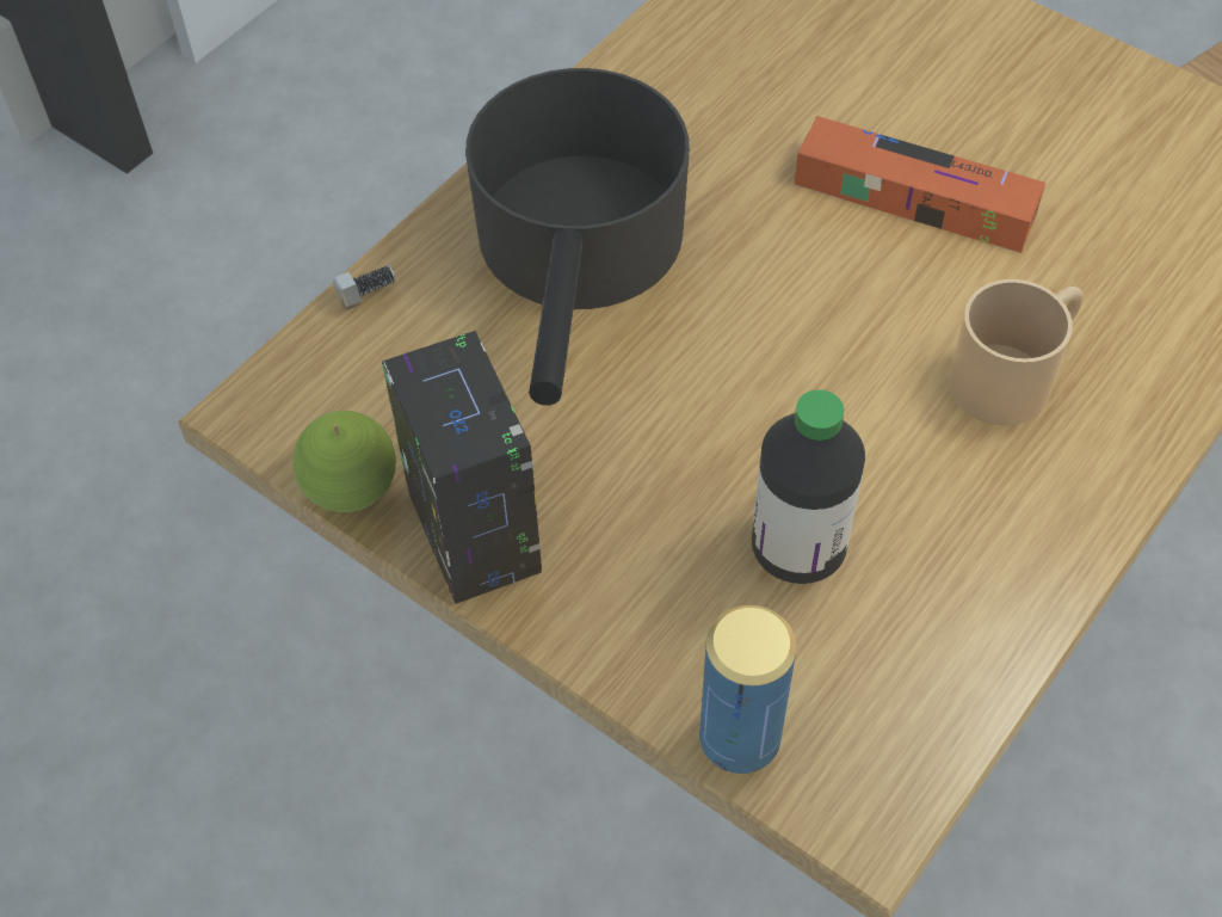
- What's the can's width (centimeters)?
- Around 5 cm
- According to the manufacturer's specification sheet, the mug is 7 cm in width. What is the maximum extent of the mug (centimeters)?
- Around 9.9 cm
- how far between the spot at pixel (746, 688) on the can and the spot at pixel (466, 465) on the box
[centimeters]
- Around 20.7 cm
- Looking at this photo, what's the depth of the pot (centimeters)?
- Around 129.2 cm
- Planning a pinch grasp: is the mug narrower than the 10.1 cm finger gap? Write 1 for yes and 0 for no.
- 1
